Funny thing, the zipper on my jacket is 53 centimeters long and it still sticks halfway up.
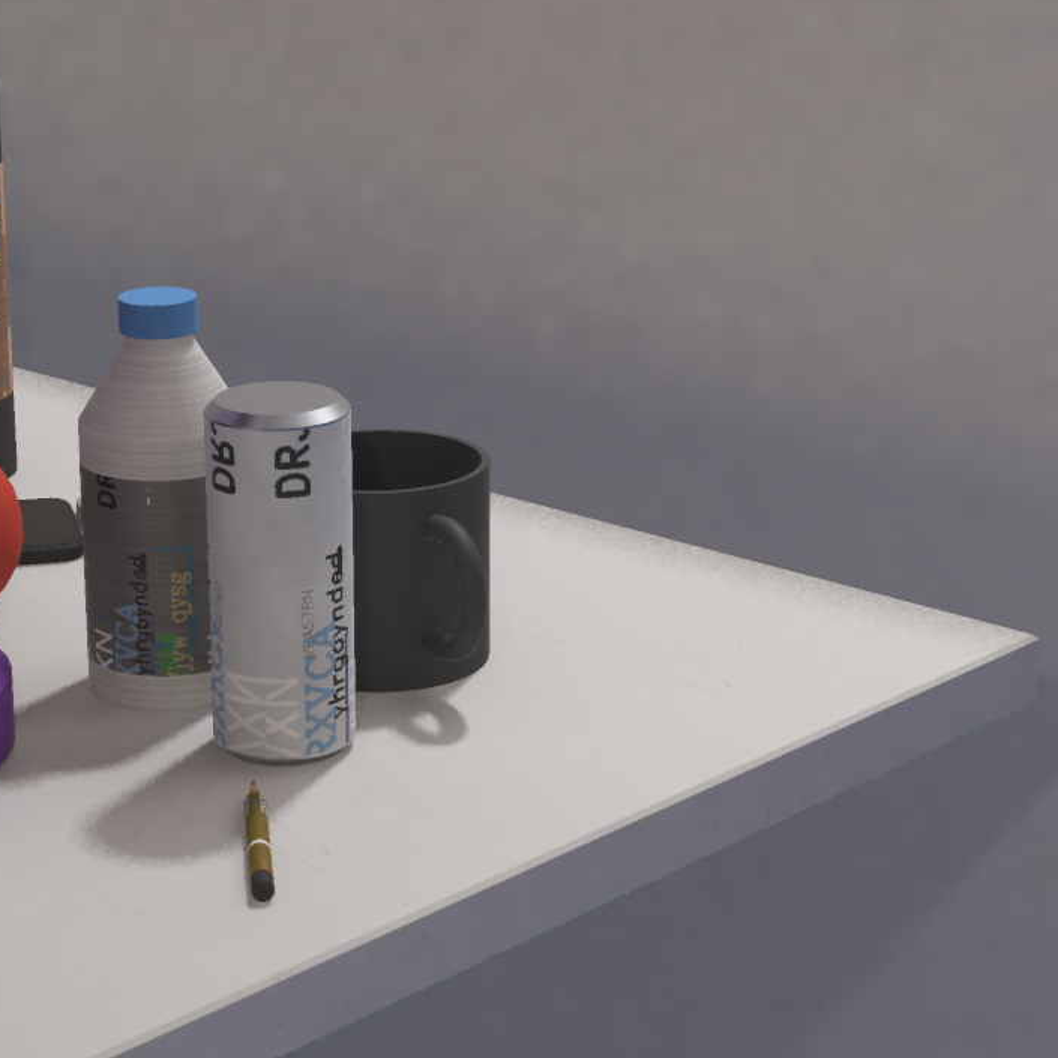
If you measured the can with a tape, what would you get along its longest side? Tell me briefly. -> 14 centimeters end to end.
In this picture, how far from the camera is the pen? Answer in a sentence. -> It's 108.4 centimeters away.
